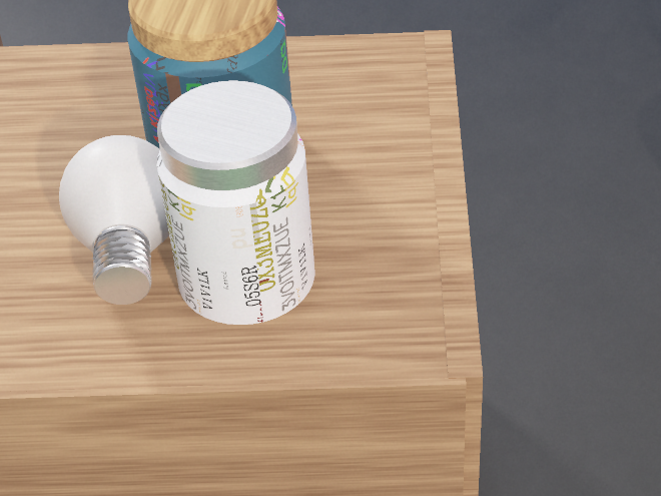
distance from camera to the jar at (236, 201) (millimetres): 589
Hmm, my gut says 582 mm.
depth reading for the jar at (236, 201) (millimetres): 589
